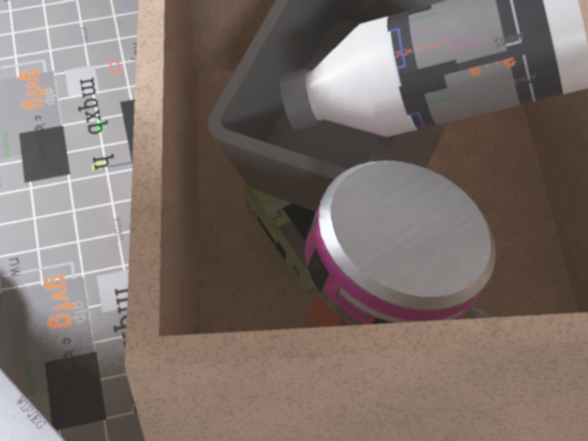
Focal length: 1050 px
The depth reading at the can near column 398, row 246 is 47 cm.
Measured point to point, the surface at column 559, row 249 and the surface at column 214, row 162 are 24 cm apart.
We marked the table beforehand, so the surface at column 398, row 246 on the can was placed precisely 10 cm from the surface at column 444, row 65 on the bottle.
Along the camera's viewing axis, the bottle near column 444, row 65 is 53 cm out.
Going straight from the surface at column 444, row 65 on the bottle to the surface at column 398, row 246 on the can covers 10 cm.
